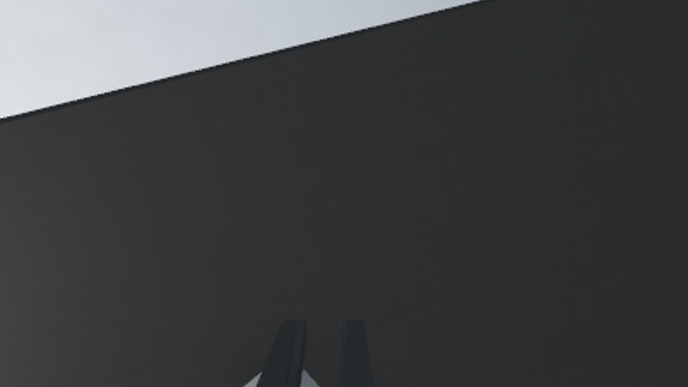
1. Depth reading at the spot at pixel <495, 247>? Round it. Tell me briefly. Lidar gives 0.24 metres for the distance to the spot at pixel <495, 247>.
Seen from the camera, the spot at pixel <495, 247> lies at a depth of 0.24 metres.
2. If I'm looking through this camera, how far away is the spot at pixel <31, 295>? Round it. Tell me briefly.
The depth of the spot at pixel <31, 295> is 0.2 metres.
